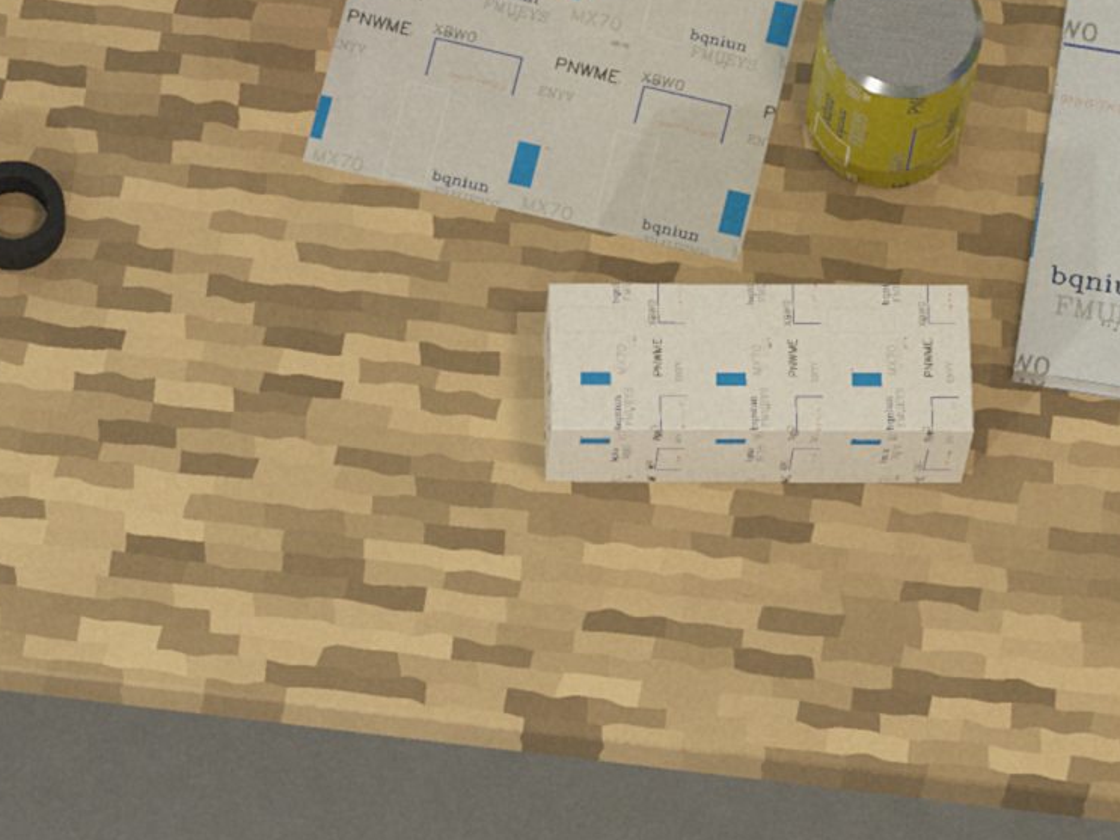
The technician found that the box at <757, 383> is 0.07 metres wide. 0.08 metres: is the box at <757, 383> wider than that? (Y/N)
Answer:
N
